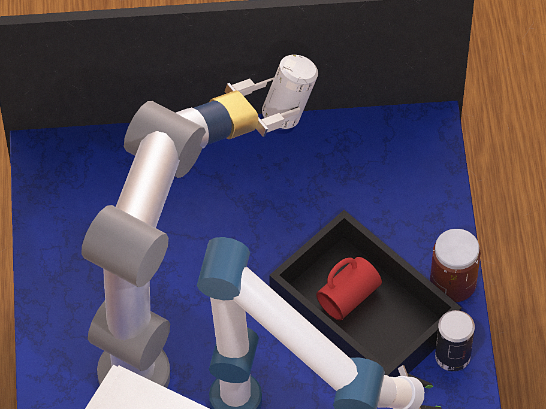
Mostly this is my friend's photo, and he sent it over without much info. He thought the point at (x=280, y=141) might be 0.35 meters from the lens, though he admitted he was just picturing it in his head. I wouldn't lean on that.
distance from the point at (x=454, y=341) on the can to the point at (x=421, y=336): 0.08 meters
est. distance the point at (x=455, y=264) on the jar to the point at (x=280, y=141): 0.5 meters
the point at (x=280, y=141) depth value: 4.78 meters
